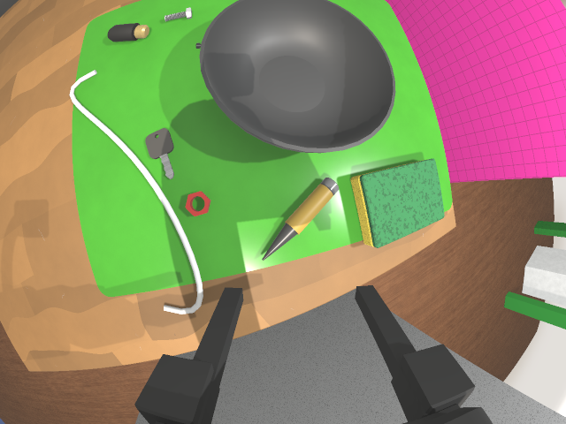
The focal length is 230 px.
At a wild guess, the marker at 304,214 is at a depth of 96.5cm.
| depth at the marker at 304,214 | 19.6cm |
